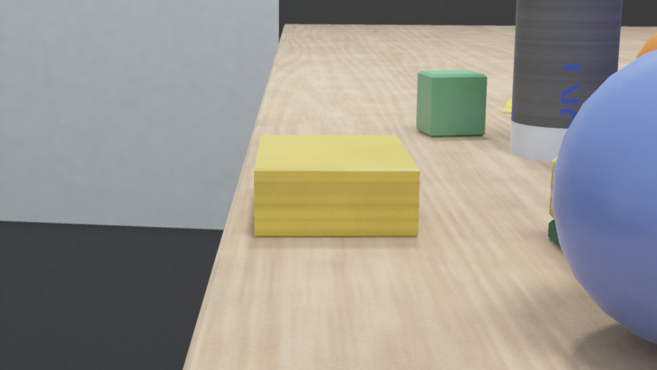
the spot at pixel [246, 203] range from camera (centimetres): 34.3
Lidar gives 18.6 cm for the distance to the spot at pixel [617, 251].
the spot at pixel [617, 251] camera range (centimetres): 18.6
